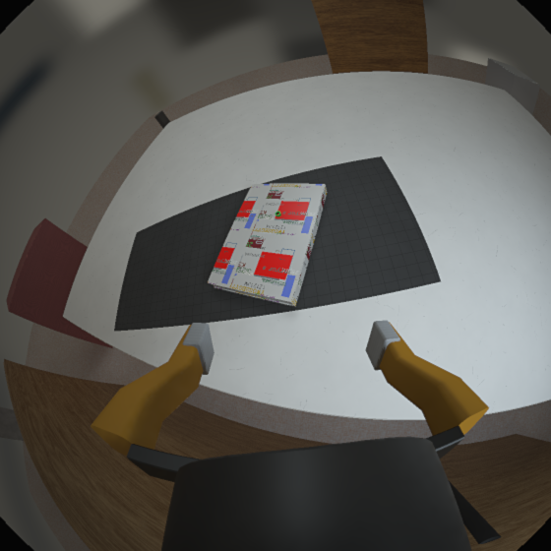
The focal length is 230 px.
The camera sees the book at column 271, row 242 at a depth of 14.6 inches.
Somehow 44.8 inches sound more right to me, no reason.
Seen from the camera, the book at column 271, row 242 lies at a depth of 14.6 inches.
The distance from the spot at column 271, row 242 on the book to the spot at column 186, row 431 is 26.3 inches.
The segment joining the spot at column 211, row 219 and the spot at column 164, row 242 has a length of 5.4 inches.
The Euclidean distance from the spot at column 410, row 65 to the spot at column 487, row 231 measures 75.5 inches.
